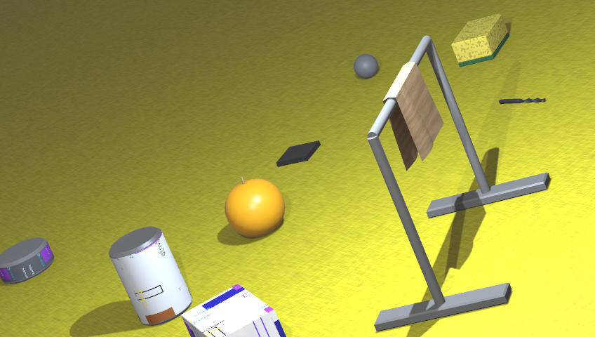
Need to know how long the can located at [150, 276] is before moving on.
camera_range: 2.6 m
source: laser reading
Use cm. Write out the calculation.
Distance from the camera = 260.0 cm, as given
Endpoints: (130, 232), (170, 320)
Size in pixels = sqrt((170 - 130)^2 + (320 - 232)^2) = 97 px
Focal length ≈ 1840 px
Actual size = distance from the camera * size in pixels / focal length = 260.0 * 97 / 1840 = 13.7 cm
